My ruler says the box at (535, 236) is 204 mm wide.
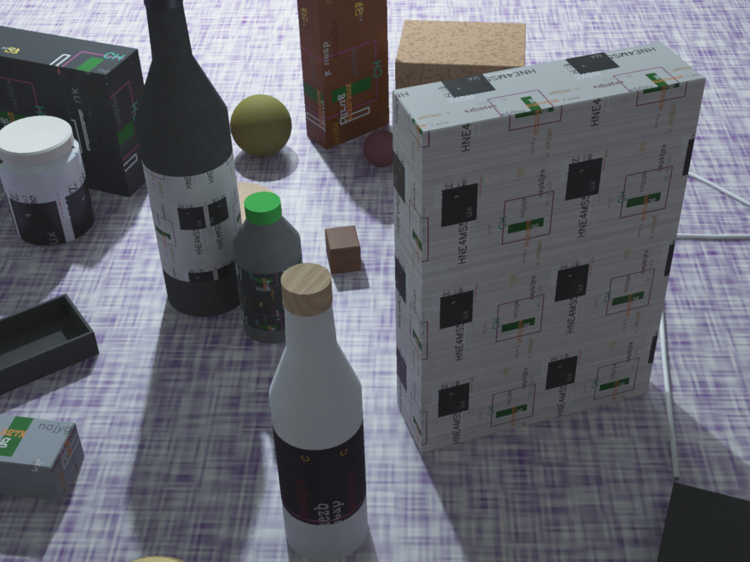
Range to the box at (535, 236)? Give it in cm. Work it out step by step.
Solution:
Physical size = 20.4 cm (given)
Opposite edges: (394, 249), (674, 245)
Size in pixels = sqrt((674 - 394)^2 + (249 - 245)^2) = 280 px
Focal length: about 1080 px
Depth = focal length * physical size / size in pixels = 1080 * 20.4 / 280 = 78.7 cm
